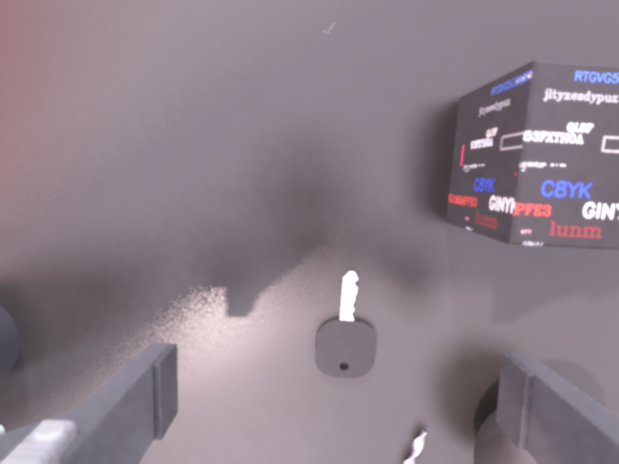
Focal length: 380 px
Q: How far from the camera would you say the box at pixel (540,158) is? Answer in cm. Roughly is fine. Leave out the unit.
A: 10
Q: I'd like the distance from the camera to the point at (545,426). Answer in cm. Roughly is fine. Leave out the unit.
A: 10
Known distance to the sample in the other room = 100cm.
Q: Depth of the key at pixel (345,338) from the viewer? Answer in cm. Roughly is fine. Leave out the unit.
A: 16
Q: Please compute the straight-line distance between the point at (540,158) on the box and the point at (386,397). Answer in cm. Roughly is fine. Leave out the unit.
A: 12
